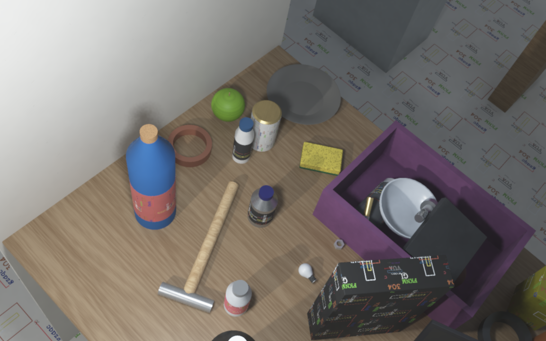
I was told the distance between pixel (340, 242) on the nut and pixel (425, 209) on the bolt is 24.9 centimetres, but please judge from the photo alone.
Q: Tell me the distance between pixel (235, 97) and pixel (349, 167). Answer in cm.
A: 31.8 centimetres
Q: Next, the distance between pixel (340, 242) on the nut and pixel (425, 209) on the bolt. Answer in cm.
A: 19.7 centimetres
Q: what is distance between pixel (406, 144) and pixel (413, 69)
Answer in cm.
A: 143.7 centimetres
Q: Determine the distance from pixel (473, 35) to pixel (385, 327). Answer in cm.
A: 207.6 centimetres
